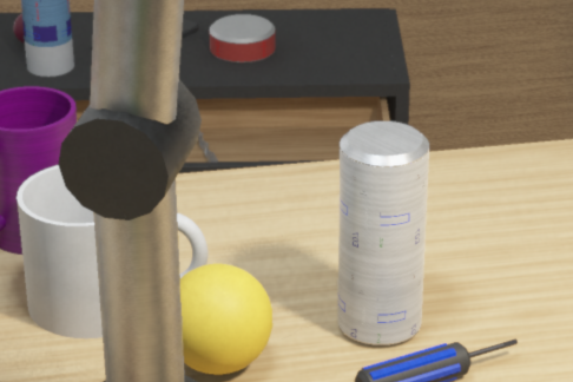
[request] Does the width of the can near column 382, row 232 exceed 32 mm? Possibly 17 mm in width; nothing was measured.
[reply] yes
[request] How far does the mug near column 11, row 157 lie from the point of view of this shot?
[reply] 1148 mm
